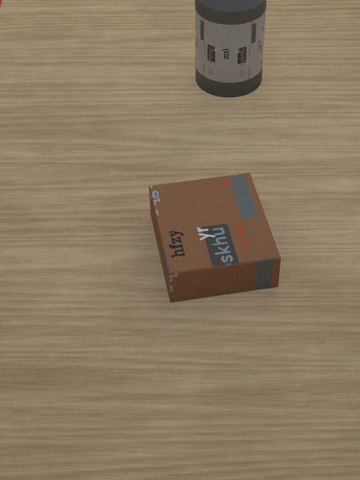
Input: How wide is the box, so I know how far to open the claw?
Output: Approximately 8 centimetres
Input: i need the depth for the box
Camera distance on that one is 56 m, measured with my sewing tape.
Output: About 56 centimetres, going by the photo. Is 56 m a typo?
